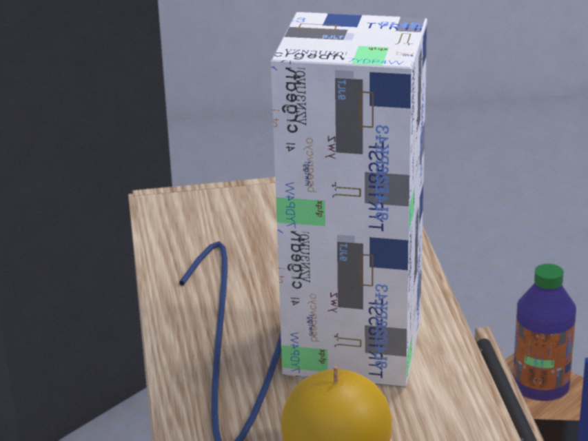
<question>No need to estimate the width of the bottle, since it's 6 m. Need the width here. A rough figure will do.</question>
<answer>It looks closer to 6 cm, so I'd double-check that 6 m.</answer>
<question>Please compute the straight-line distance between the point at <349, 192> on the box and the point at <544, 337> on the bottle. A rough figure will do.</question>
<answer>approx. 76 cm</answer>
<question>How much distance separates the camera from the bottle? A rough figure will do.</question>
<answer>approx. 152 cm</answer>
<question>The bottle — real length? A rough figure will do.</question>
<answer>approx. 15 cm</answer>
